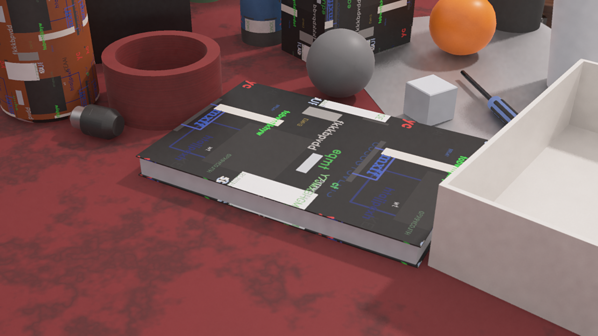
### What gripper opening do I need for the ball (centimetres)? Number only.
5.7

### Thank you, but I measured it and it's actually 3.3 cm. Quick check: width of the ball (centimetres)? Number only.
3.3

